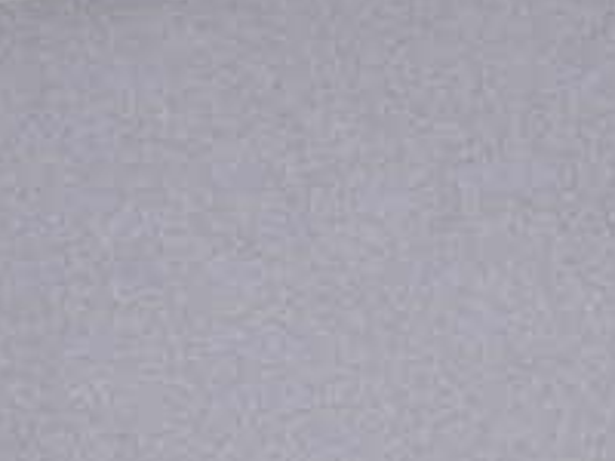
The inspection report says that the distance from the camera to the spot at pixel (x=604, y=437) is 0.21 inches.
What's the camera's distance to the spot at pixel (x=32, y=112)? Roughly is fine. About 8 inches.
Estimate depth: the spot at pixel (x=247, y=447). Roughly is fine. About 9 inches.
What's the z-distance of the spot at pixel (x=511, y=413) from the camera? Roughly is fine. About 9 inches.
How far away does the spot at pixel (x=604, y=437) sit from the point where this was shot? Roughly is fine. About 9 inches, going by the photo. Is 0.21 inches a typo?
